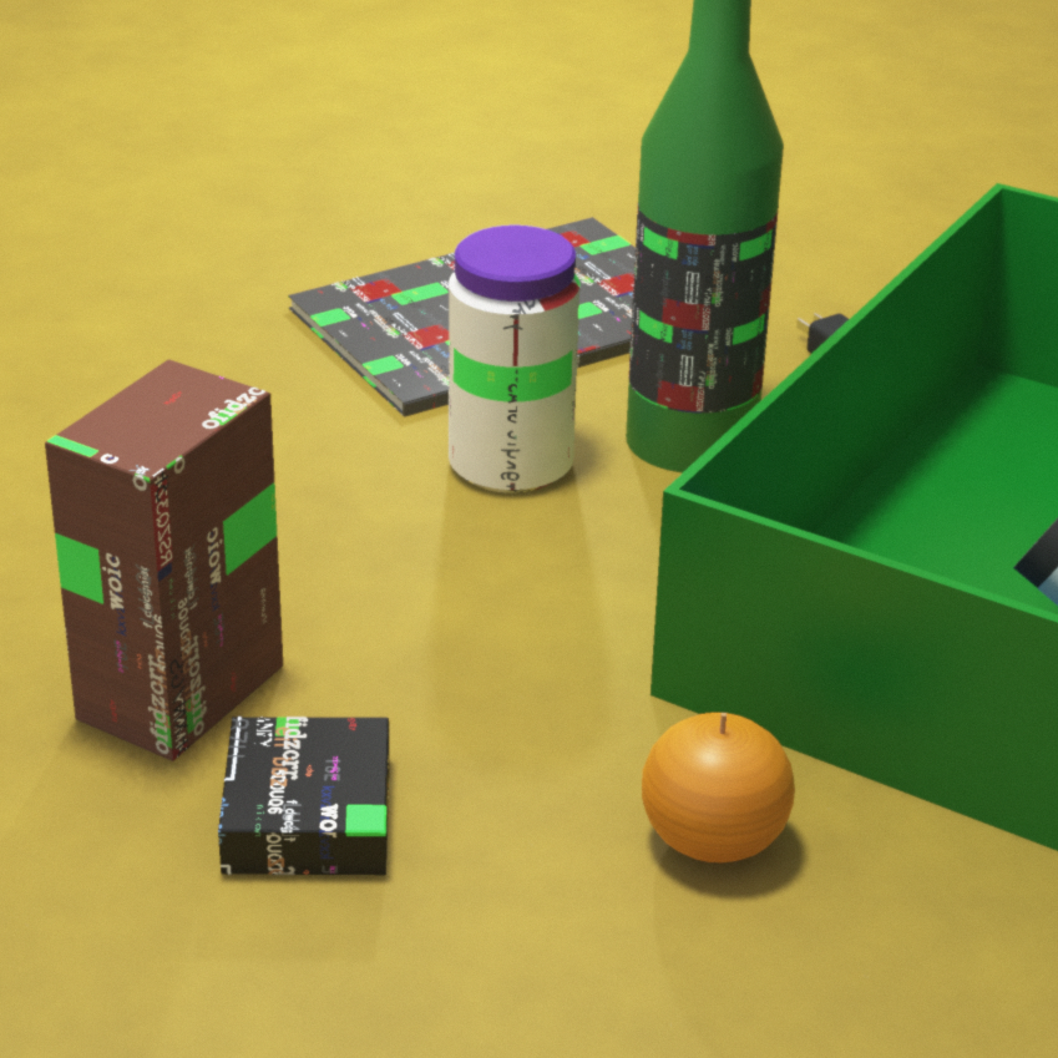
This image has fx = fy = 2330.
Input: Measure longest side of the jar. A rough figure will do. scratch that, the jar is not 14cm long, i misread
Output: 15cm
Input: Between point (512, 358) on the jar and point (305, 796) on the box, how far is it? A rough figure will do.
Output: 32cm
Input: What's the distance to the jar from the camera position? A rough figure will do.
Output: 126cm
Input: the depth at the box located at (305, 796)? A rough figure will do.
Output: 106cm
